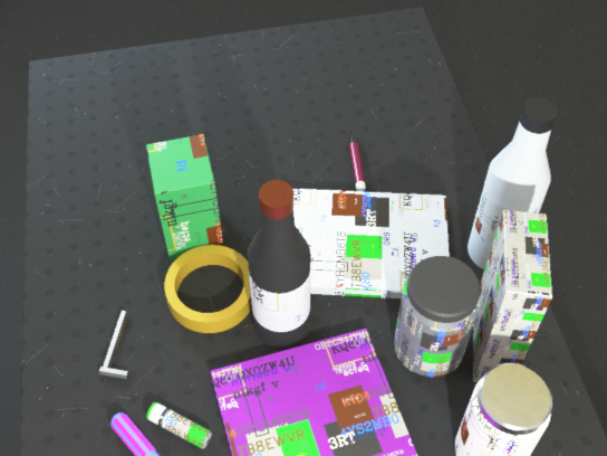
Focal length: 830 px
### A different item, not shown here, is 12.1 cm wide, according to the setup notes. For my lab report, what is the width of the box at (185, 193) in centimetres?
6.1 cm or so.

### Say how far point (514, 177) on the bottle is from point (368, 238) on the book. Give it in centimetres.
19.5 cm or so.

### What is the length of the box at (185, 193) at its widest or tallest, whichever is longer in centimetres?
Probably 12.5 cm.

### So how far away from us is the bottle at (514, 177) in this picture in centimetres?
The depth is 80.6 cm.

